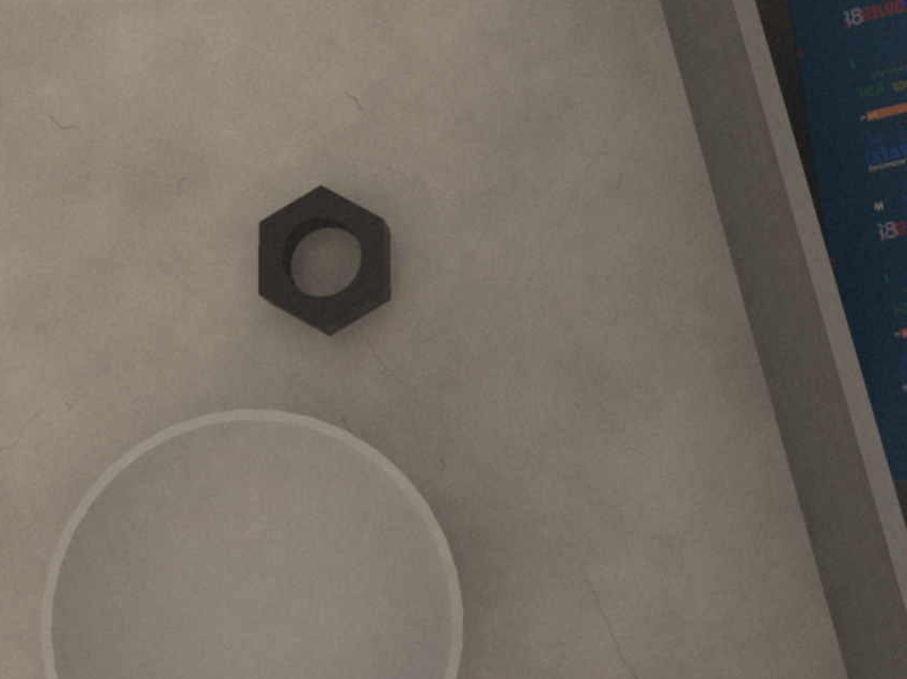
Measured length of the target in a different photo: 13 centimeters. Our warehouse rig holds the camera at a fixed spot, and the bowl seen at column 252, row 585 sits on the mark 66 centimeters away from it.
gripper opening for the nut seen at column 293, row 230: 4 centimeters
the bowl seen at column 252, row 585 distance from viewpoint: 66 centimeters
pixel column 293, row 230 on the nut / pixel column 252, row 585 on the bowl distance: 11 centimeters
